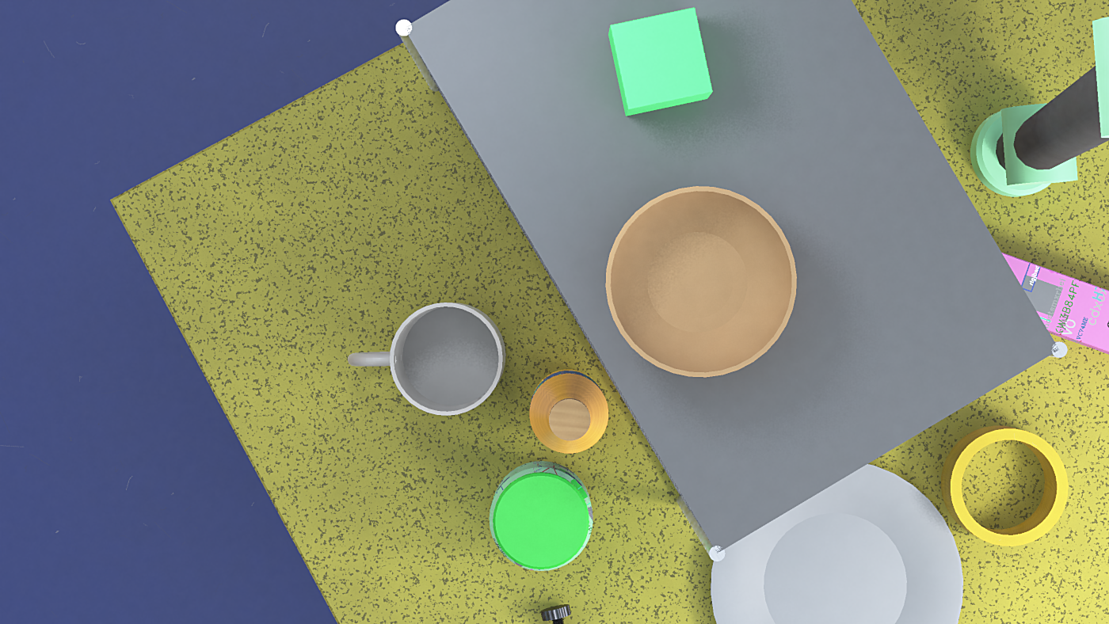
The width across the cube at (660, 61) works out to 6 centimetres.
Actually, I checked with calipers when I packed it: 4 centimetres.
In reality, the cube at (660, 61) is 4 centimetres wide.
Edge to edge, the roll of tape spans 7 centimetres.
